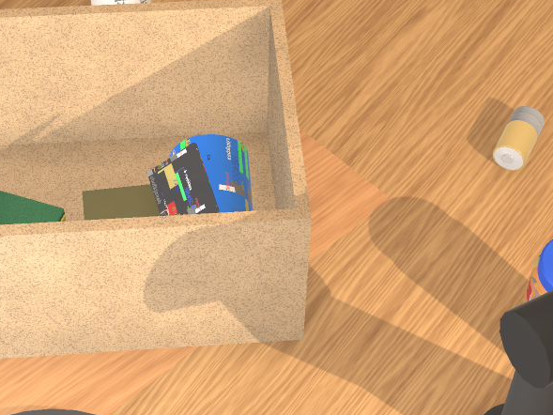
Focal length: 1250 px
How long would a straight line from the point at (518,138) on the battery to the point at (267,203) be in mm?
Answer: 254 millimetres.
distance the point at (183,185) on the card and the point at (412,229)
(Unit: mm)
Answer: 245 millimetres.
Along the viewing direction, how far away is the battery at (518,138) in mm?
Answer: 1218 millimetres.
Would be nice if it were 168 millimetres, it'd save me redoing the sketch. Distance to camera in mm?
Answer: 1218 millimetres.
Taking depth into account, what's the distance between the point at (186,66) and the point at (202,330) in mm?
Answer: 260 millimetres.
